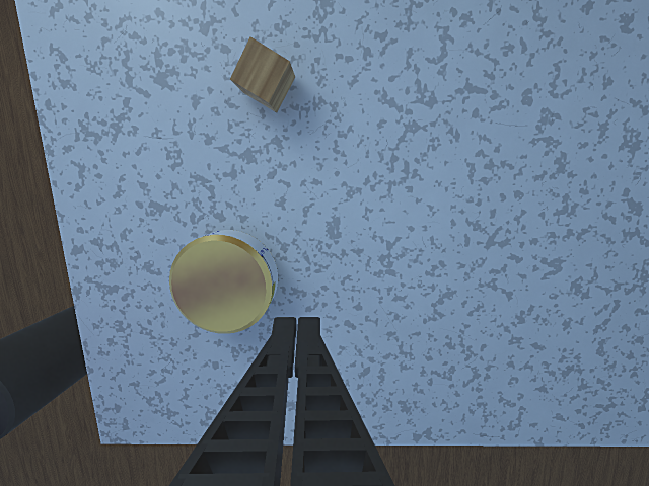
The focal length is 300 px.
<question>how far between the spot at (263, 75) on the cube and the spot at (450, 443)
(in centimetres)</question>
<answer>Roughly 37.4 centimeters.</answer>
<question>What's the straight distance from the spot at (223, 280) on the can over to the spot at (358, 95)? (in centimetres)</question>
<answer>Roughly 18.5 centimeters.</answer>
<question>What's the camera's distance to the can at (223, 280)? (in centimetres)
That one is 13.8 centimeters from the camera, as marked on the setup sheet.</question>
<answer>13.8 centimeters.</answer>
